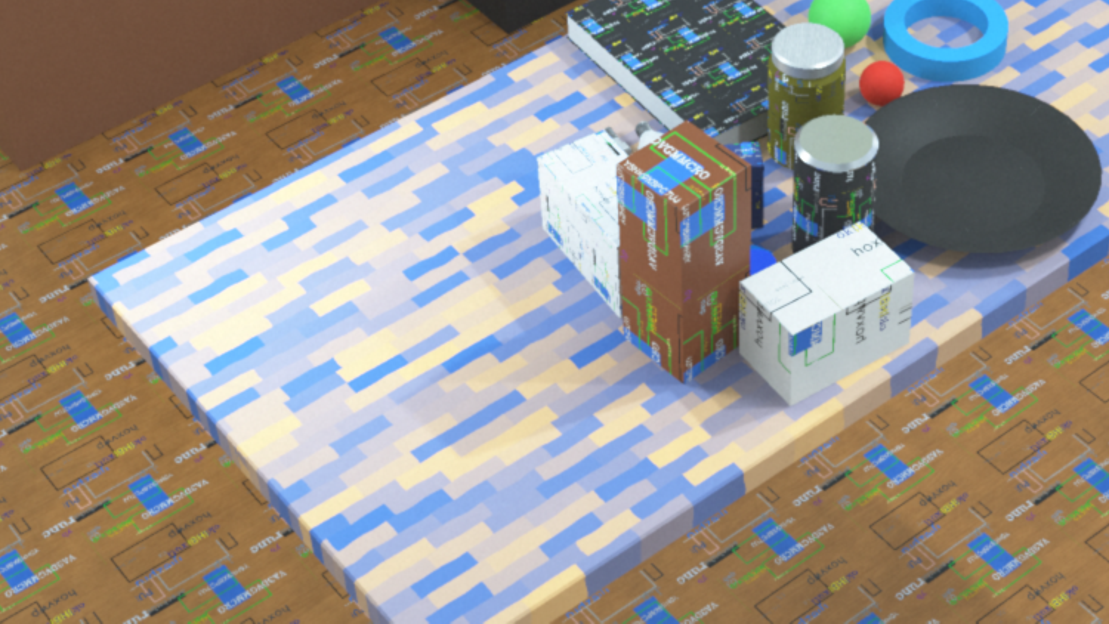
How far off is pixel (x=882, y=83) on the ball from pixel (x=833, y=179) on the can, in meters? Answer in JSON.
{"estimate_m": 0.23}

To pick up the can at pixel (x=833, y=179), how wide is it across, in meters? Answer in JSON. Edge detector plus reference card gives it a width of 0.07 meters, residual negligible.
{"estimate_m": 0.07}

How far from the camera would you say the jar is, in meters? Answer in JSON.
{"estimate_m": 2.02}

